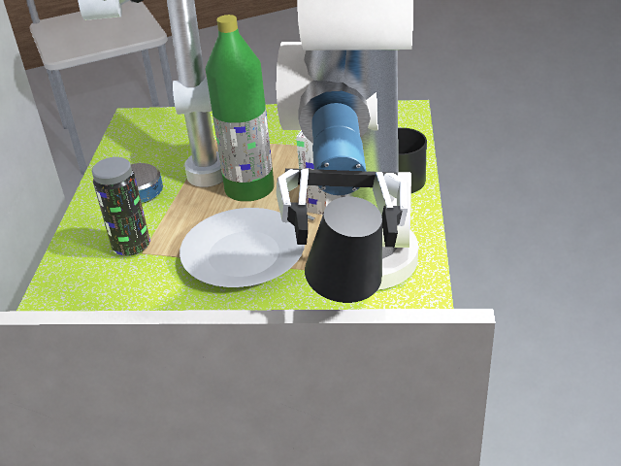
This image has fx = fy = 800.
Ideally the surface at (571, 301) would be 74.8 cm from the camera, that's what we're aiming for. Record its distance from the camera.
~231.6 cm
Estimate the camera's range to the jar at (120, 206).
~120.7 cm
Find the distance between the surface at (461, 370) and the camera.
~84.1 cm
